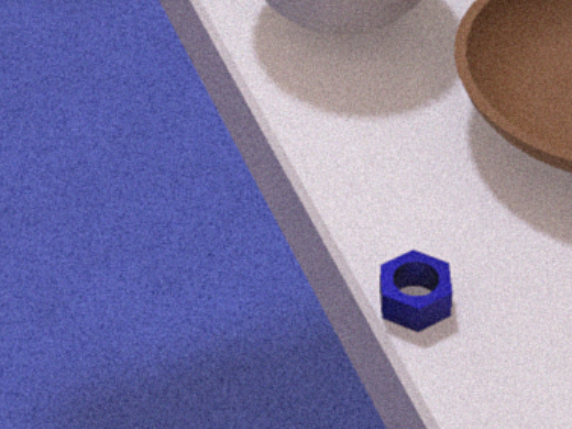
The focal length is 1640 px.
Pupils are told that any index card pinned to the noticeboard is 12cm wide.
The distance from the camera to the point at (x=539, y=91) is 42.5cm.
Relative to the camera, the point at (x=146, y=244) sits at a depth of 128.7cm.
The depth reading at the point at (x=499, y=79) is 42.4cm.
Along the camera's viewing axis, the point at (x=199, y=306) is 124cm out.
